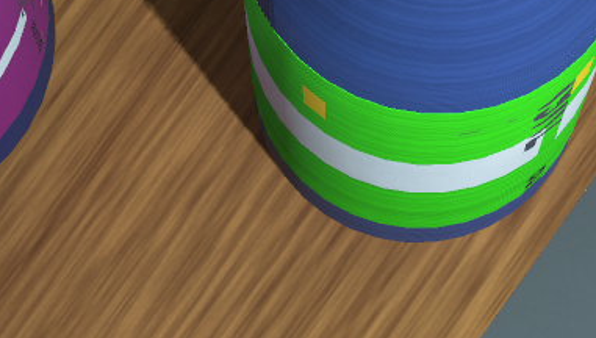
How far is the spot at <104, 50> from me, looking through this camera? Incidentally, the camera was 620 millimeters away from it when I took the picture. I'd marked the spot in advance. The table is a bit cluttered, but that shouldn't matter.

Depth: 620 millimeters.

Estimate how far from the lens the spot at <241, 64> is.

The camera is 619 millimeters from the spot at <241, 64>.

